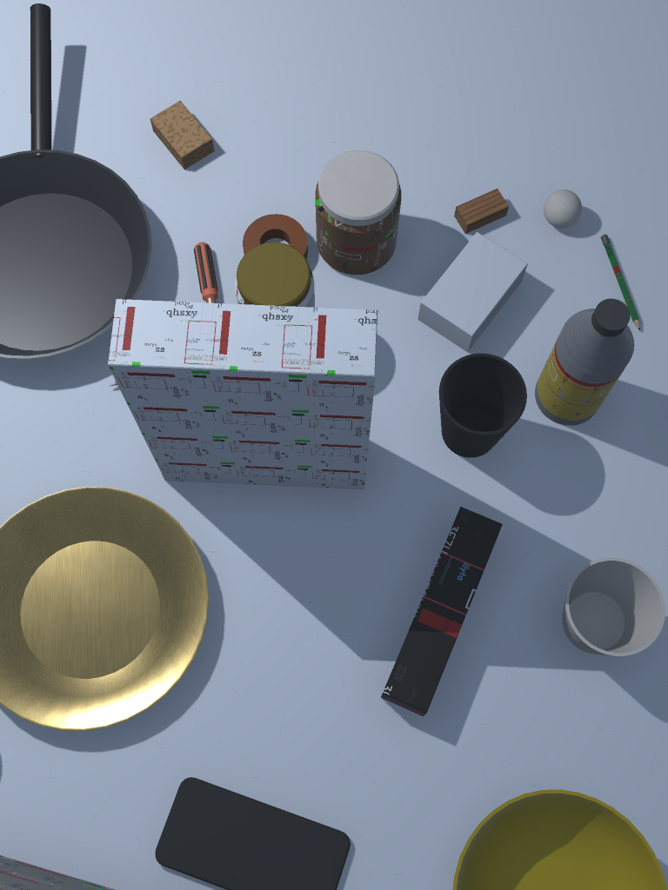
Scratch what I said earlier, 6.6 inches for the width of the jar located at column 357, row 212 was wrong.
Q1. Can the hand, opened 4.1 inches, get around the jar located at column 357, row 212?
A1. yes

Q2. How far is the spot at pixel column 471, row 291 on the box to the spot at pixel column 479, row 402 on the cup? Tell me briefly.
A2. Somewhere around 4.5 inches.

